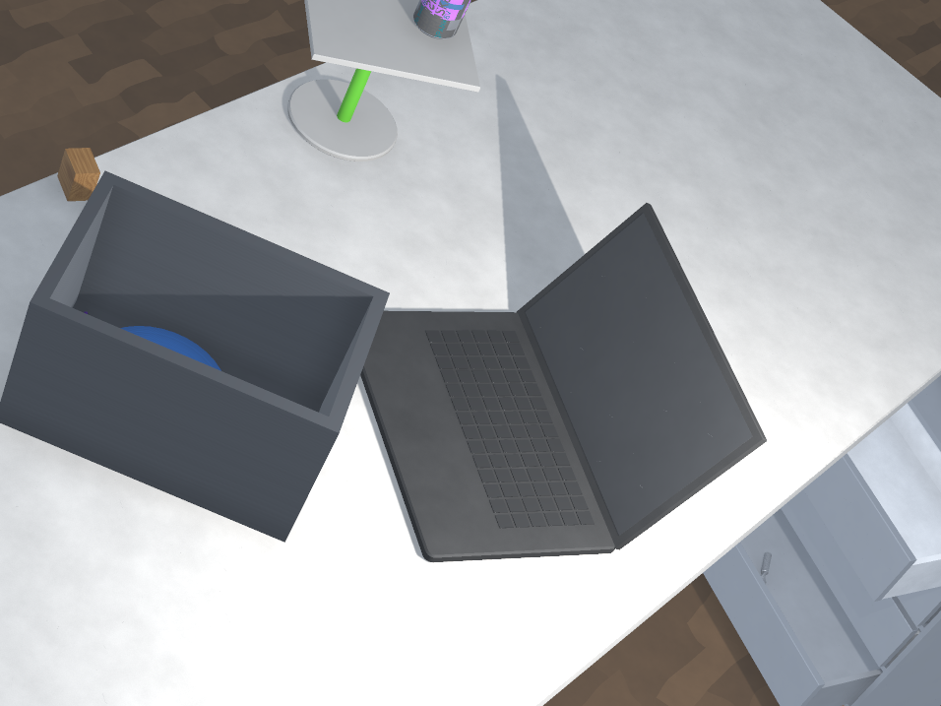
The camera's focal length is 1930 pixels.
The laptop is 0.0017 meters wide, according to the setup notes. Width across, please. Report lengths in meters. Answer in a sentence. 0.0017 meters can't be right. It looks like about 0.36 meters.
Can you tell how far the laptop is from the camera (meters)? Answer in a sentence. It's about 2.08 meters away.
